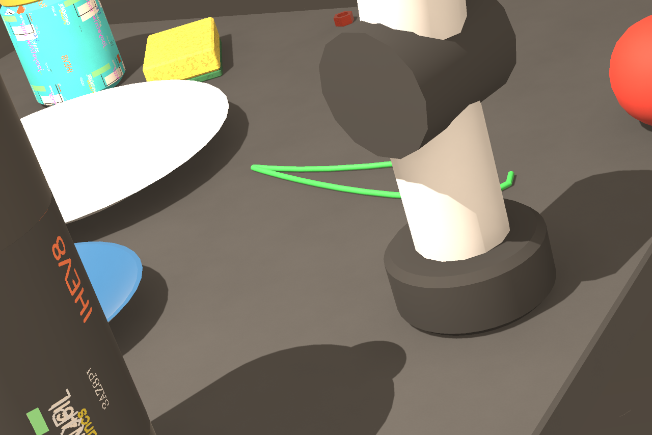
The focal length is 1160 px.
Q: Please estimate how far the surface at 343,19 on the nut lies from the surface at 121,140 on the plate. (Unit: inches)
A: It comes to 9.6 inches.
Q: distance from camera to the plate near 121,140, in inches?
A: 37 inches or so.
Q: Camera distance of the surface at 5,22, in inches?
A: Close to 41.2 inches.
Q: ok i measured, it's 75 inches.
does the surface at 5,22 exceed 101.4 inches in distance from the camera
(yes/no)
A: No.
